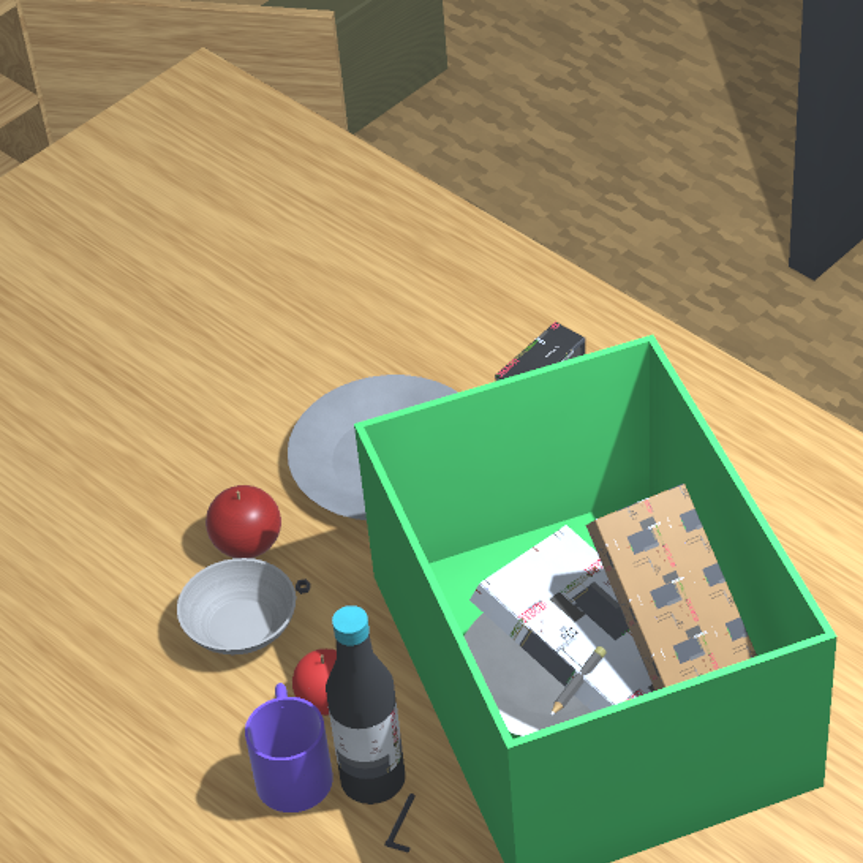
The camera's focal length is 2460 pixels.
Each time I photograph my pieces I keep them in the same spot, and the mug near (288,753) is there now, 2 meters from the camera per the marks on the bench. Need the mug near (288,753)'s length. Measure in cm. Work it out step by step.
Depth = 200.0 cm (from the question)
Opposite edges: (276, 687), (300, 809)
Size in pixels = sqrt((300 - 276)^2 + (809 - 687)^2) = 124 px
Physical size = depth * size in pixels / focal length = 200.0 * 124 / 2460 = 10.1 cm
